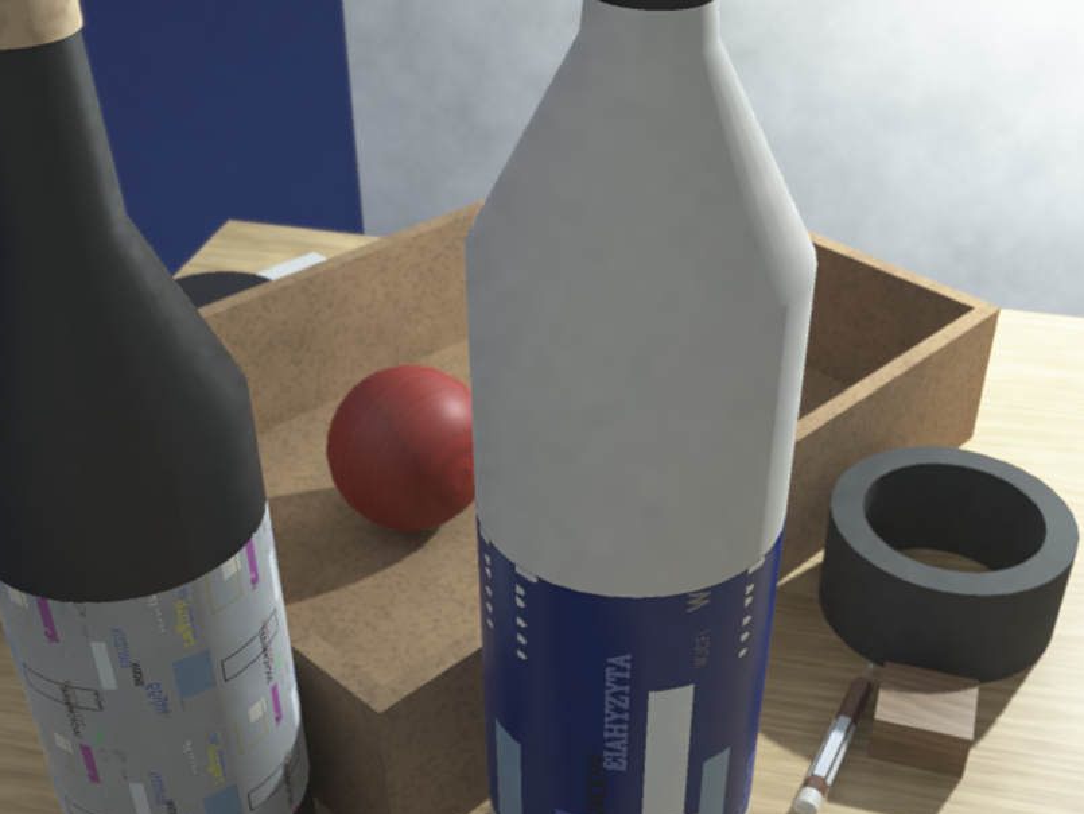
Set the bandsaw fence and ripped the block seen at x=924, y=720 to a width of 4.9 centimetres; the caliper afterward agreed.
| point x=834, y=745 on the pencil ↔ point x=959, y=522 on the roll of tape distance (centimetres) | 19.9 |
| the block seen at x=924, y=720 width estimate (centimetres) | 4.9 |
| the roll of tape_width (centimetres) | 13.1 |
